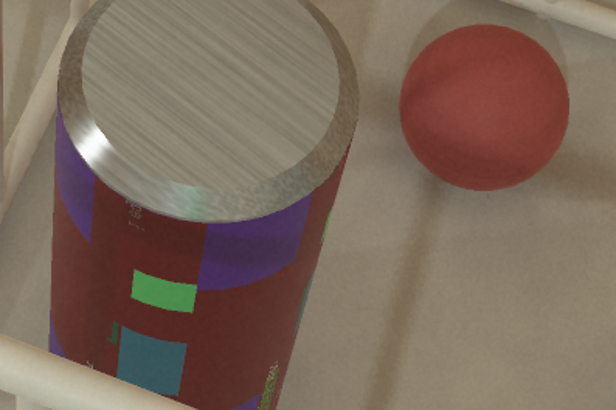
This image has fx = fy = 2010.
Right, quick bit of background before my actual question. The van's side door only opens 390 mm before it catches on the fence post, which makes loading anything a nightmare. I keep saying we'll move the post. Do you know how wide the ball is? about 39 mm
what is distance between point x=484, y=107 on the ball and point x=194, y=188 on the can about 145 mm
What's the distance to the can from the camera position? about 339 mm
